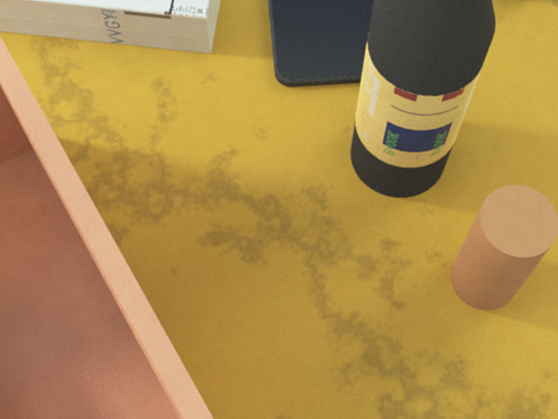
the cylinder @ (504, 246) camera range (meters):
0.425
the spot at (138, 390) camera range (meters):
0.475
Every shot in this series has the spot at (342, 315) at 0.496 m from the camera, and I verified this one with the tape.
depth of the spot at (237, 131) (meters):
0.547
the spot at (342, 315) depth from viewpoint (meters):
0.496
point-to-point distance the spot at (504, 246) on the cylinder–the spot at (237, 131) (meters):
0.196
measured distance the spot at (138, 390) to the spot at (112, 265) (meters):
0.168
